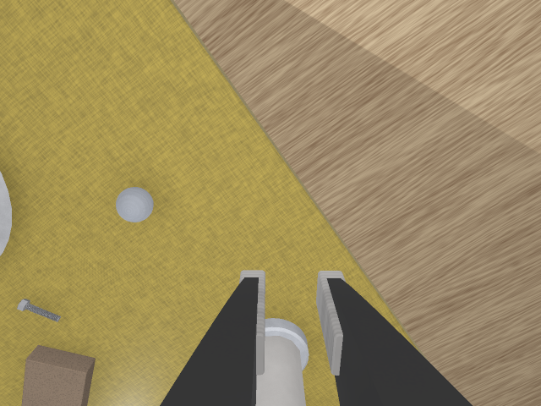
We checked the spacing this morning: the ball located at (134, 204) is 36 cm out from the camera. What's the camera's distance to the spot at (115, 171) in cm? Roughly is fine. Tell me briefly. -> 38 cm.
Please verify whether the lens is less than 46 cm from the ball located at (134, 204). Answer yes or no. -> yes
